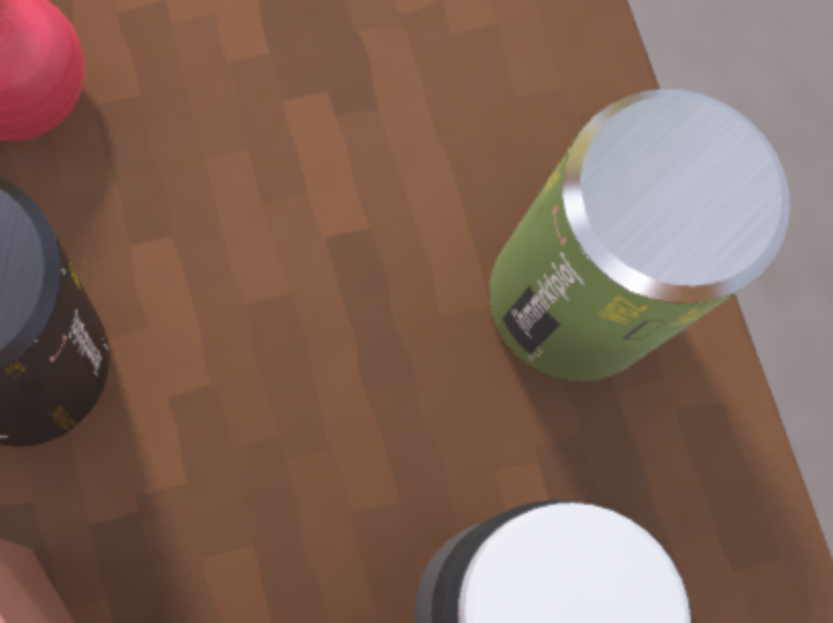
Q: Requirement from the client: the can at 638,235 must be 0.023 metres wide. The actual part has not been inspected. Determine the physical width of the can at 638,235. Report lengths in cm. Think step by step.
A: Distance ≈ 34.9 cm
Opposite edges: (570, 146), (692, 322)
Size in the image = sqrt((692 - 570)^2 + (322 - 146)^2) = 214 px
Focal length ≈ 1180 px
Real size = distance * size in the image / focal length = 34.9 * 214 / 1180 = 6.3 cm
